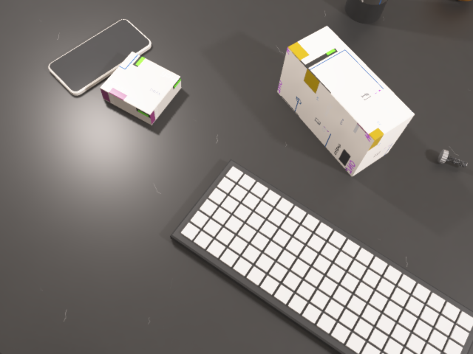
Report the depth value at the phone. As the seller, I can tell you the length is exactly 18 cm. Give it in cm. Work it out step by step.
Real span ≈ 18.0 cm (from the question)
Edges: (60, 82), (138, 30)
Apparent span = √((138 - 60)² + (82 - 30)²) = 94 px
Focal length ≈ 500 px
Distance from the camera = focal length × real span / apparent span = 500 × 18.0 / 94 = 95.7 cm
